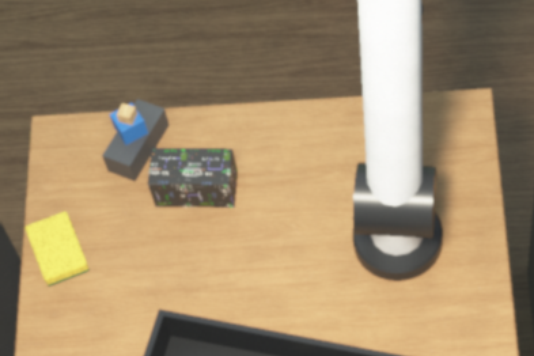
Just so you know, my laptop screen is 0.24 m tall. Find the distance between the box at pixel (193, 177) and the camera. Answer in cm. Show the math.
True size ~ 9.6 cm
Edges: (192, 148), (192, 207)
Apparent size = 207 - 148 = 59 px
Focal length ~ 1510 px
Distance = focal length * true size / apparent size = 1510 * 9.6 / 59 = 245.7 cm
